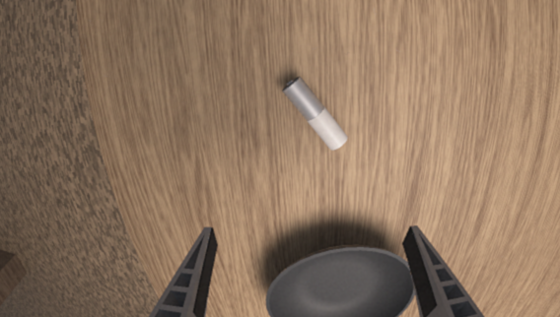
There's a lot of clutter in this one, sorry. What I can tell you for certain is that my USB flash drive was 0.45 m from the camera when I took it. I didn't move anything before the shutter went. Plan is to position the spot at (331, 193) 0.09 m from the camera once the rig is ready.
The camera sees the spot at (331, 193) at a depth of 0.21 m.
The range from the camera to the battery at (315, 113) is 0.17 m.
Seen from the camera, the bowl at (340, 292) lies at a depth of 0.25 m.
